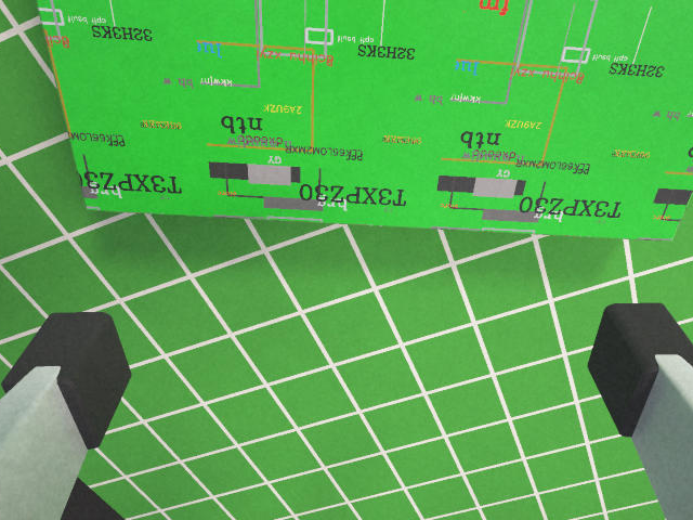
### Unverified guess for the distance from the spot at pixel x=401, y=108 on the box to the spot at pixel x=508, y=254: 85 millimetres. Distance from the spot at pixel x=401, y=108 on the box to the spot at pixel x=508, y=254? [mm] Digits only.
83

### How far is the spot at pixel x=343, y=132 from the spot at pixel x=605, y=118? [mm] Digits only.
75

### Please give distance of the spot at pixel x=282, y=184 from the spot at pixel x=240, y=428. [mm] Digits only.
147

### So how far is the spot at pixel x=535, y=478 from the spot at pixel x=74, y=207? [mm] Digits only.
253

